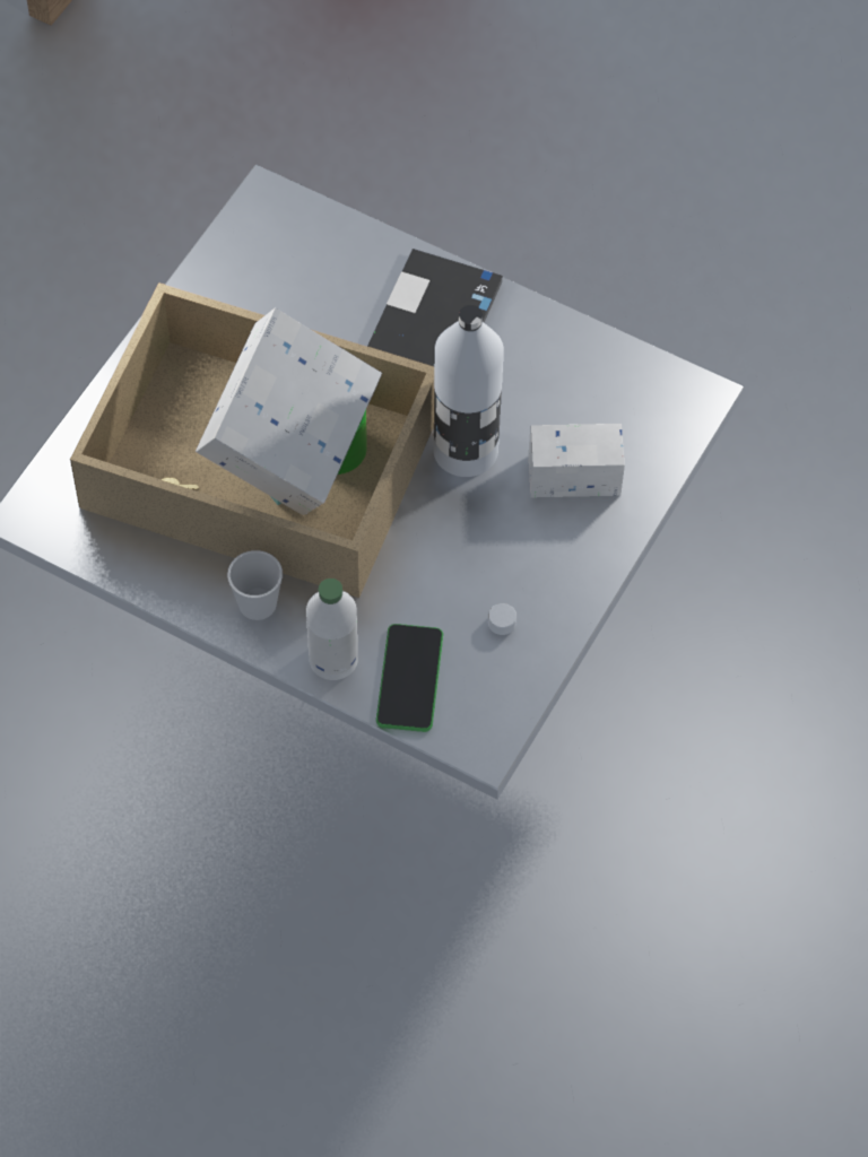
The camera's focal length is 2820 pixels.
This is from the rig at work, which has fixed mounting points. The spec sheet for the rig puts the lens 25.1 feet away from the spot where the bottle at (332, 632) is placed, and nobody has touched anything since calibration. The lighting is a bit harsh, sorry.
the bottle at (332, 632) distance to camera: 25.1 feet
